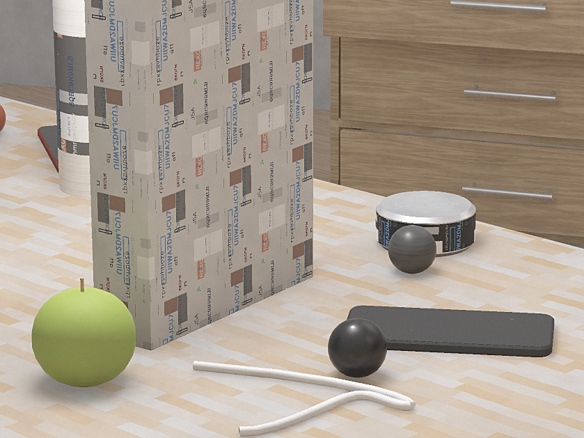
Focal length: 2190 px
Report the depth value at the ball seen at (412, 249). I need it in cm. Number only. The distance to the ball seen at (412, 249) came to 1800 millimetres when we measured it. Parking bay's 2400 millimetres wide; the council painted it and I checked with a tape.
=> 180
